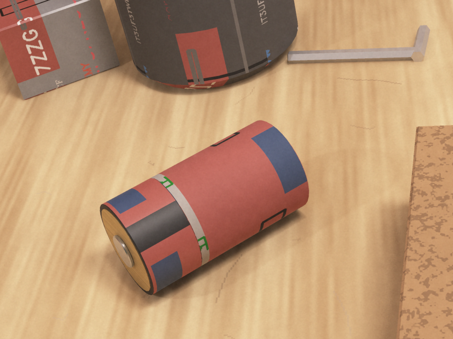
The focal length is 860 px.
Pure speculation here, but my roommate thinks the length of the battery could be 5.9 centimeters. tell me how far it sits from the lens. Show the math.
Physical size ~ 6.6 cm
Endpoints: (117, 254), (294, 150)
Size in pixels = sqrt((294 - 117)**2 + (254 - 150)**2) = 205 px
Depth = focal length * physical size / size in pixels = 860 * 6.6 / 205 = 27.7 cm
